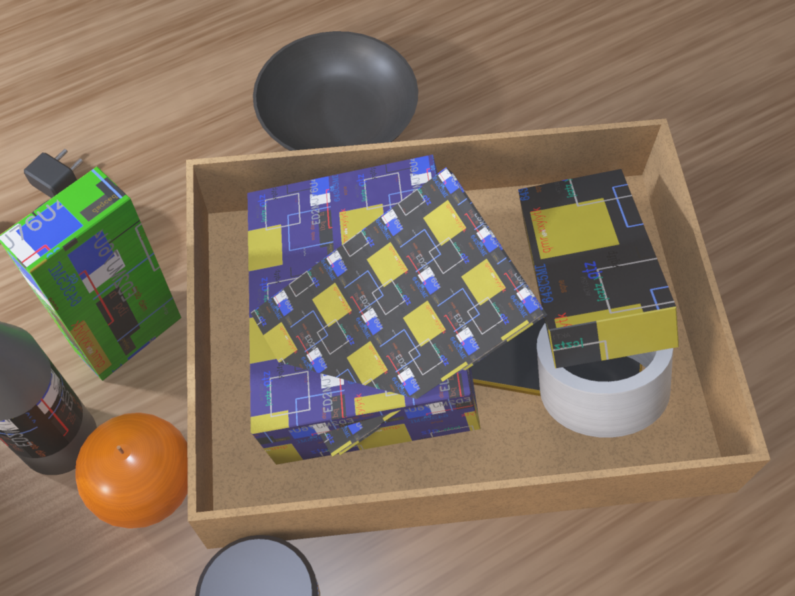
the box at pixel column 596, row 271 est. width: 88 millimetres
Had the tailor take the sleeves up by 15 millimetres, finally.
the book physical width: 164 millimetres
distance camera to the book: 669 millimetres
